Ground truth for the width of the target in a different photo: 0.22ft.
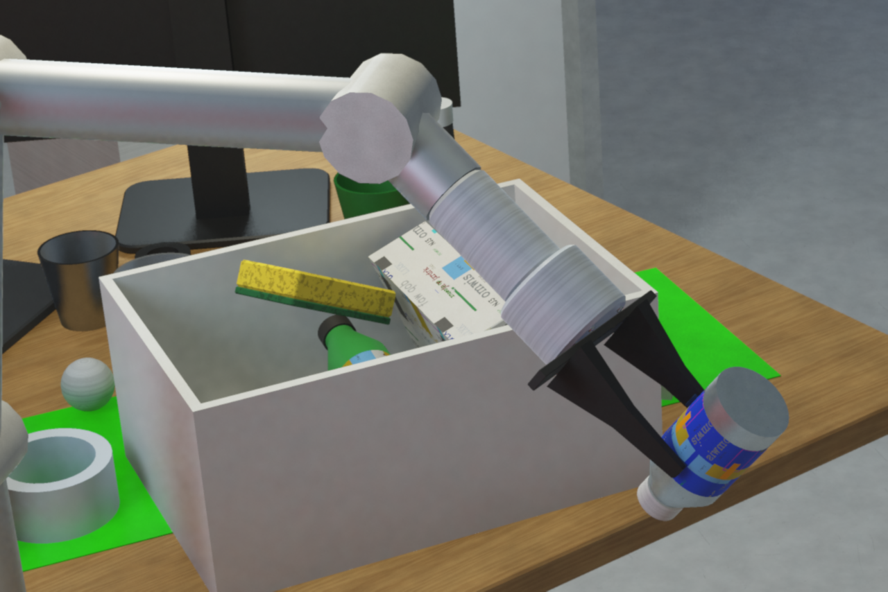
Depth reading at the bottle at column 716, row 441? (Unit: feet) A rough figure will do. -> 5ft
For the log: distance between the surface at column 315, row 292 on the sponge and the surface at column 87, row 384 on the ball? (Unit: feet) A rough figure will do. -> 1ft
